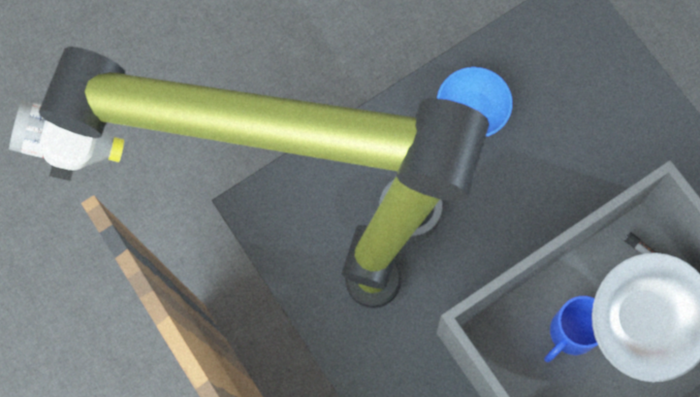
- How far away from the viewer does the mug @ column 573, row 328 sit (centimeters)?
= 163.8
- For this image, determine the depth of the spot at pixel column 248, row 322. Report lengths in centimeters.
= 229.1
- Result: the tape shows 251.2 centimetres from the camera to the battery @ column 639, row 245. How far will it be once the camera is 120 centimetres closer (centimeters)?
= 131.2
